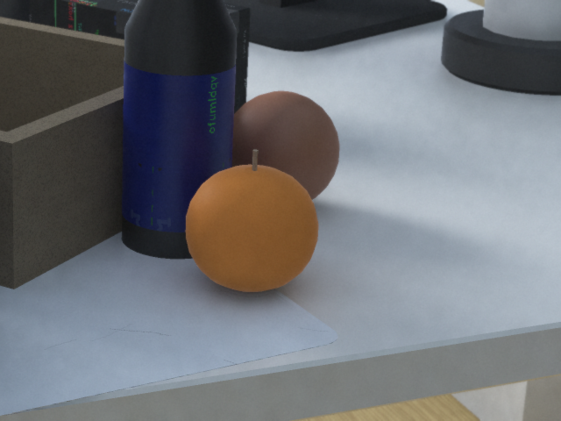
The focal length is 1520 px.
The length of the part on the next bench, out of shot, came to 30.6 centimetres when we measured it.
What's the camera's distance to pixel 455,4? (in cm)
approx. 140.2cm

